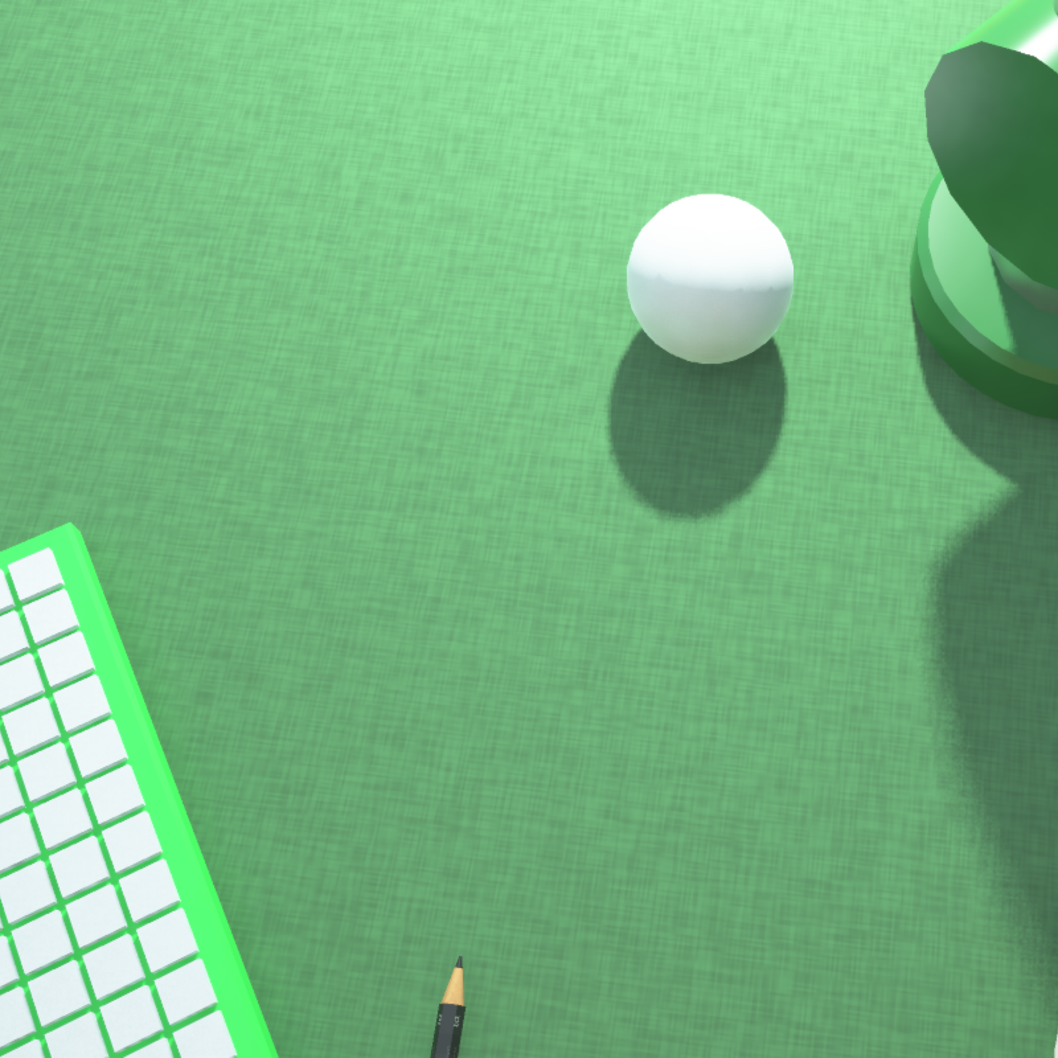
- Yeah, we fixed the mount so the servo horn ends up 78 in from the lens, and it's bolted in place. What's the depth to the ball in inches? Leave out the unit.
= 22.9
